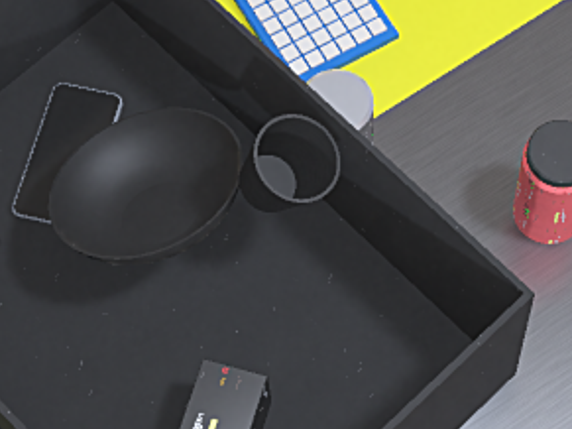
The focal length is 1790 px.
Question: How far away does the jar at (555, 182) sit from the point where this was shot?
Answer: It's roughly 1.67 m from the lens.

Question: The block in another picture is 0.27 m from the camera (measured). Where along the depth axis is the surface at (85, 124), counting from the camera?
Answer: Looks like 1.87 m.

